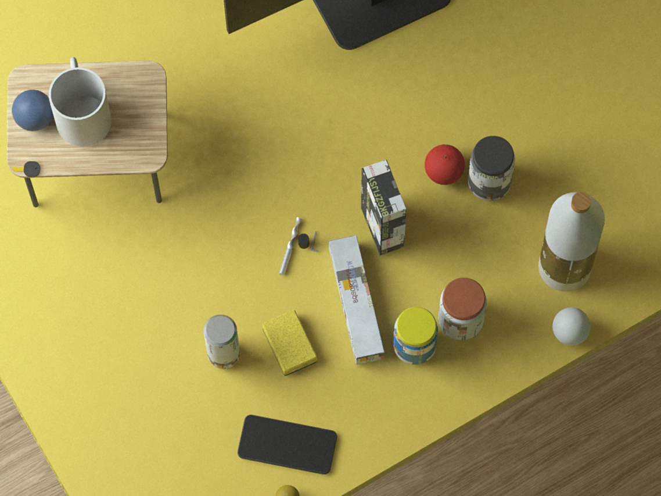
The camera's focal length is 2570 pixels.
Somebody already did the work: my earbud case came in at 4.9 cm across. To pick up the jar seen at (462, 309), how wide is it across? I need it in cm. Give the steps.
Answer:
Depth: about 411.4 cm
Endpoints: (439, 305), (485, 312)
Size in the image = sqrt((485 - 439)^2 + (312 - 305)^2) = 47 px
Actual size = depth * size in the image / focal length = 411.4 * 47 / 2570 = 7.5 cm
